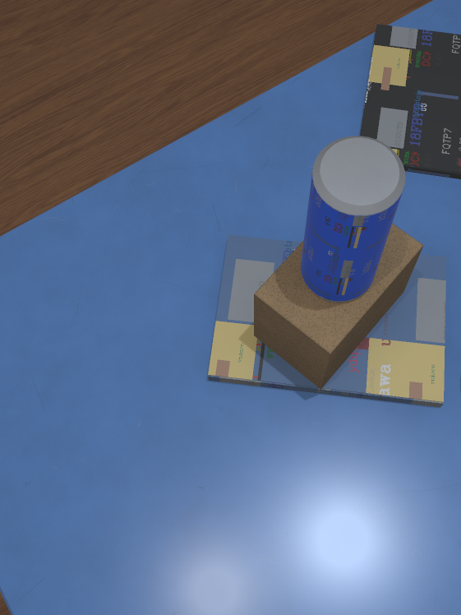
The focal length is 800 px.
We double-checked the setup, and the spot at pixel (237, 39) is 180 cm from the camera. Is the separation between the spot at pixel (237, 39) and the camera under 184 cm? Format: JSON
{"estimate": true}
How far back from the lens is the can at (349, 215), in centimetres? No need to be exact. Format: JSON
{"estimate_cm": 43}
